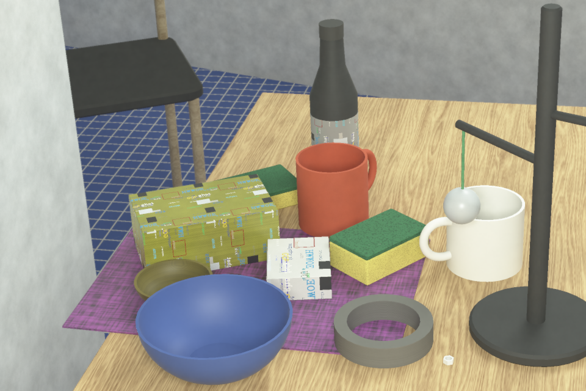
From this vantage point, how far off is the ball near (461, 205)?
about 1.31 meters
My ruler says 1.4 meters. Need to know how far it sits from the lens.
1.4 meters
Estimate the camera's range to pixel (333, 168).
about 1.65 meters
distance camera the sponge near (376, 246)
about 1.49 meters
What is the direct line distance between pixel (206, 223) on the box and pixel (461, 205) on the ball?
about 0.32 meters
